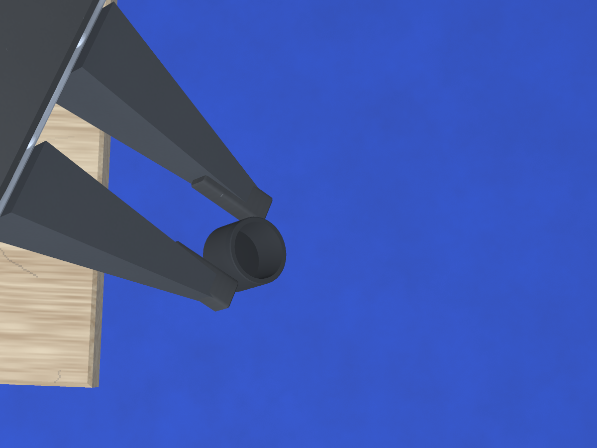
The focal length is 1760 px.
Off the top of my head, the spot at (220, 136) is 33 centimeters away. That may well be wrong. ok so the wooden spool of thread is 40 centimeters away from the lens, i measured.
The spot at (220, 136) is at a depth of 176.3 centimeters.
